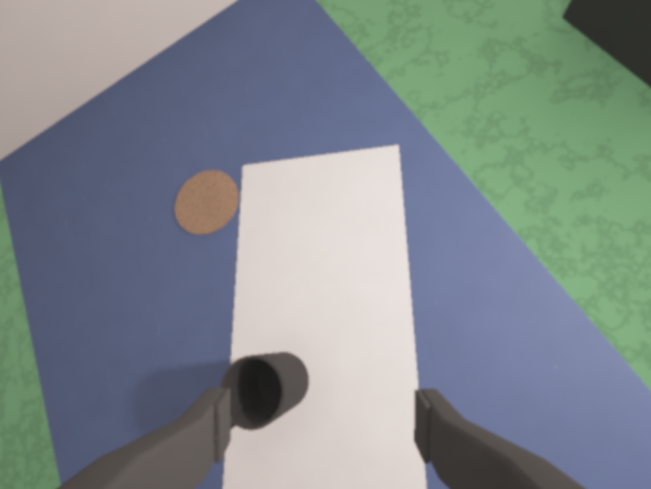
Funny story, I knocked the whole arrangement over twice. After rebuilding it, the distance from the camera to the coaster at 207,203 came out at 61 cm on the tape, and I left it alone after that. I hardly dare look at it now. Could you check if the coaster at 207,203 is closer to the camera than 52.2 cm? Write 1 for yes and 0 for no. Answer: 0
